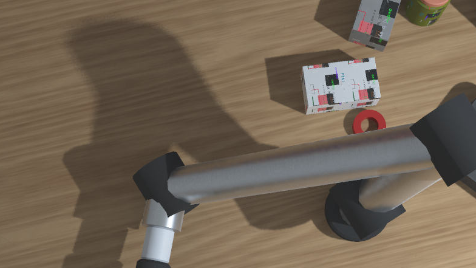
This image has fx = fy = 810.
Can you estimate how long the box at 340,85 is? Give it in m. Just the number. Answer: 0.13
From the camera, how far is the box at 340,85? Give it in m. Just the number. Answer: 1.43
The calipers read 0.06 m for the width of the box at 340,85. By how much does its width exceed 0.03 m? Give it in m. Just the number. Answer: 0.03
